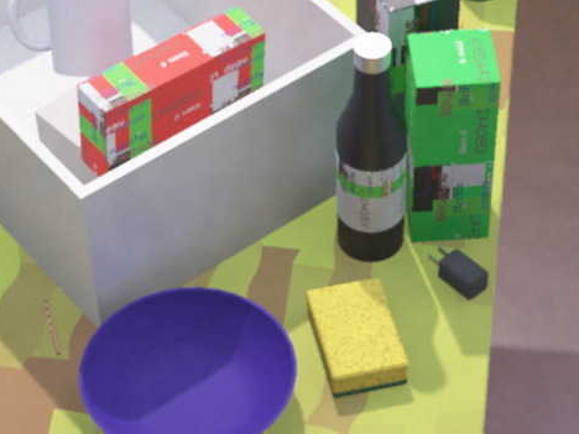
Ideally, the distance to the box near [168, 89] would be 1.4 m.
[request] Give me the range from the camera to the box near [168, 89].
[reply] 1.6 m.
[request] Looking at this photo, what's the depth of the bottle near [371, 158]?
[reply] 1.6 m.
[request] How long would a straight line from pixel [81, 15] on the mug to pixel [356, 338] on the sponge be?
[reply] 0.4 m.
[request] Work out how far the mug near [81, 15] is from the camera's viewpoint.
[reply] 1.7 m.
